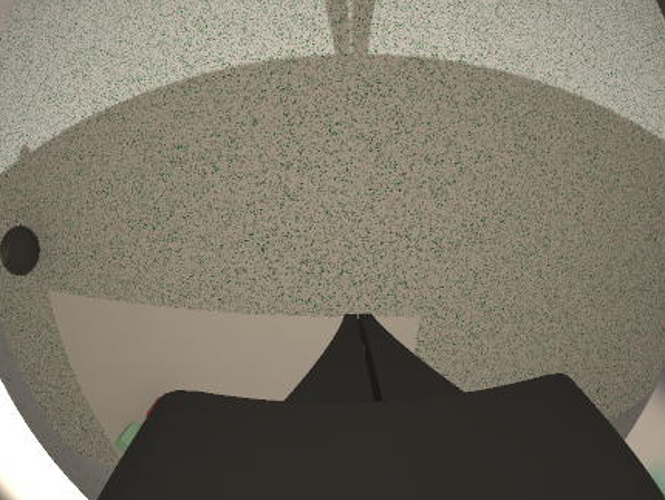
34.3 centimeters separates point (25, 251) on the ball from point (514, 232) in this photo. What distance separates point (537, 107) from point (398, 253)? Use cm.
Approx. 13.3 cm
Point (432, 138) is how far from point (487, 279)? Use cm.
Approx. 8.7 cm
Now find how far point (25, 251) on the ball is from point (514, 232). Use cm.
34.3 cm
